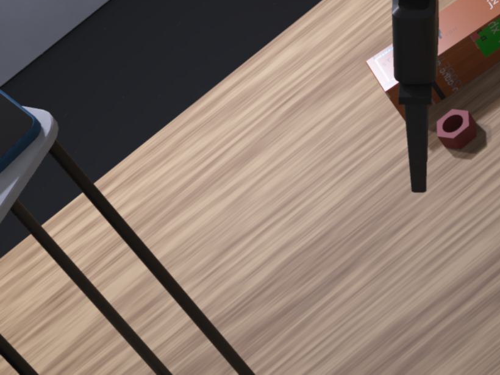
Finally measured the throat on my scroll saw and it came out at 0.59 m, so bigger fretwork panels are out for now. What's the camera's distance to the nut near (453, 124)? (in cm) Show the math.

Actual span ≈ 2.9 cm
Endpoints: (440, 142), (471, 116)
Span in pixels = √((471 − 440)² + (142 − 116)²) = 40 px
Focal length ≈ 2650 px
Distance = focal length × actual span / span in pixels = 2650 × 2.9 / 40 = 192.1 cm
